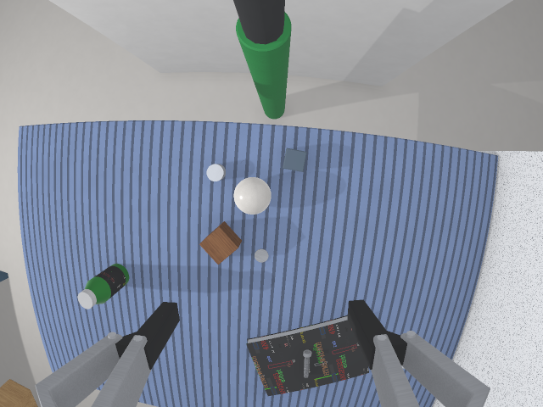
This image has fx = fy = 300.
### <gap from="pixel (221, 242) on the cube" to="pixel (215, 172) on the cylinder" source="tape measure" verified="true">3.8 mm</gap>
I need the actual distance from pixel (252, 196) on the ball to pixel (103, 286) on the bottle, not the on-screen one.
288 mm.

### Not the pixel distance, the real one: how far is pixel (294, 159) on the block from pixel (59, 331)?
660 mm.

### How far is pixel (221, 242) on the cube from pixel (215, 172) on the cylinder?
About 109 mm, going by the photo. Is 3.8 mm a typo?

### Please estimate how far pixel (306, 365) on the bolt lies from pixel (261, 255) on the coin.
226 mm.

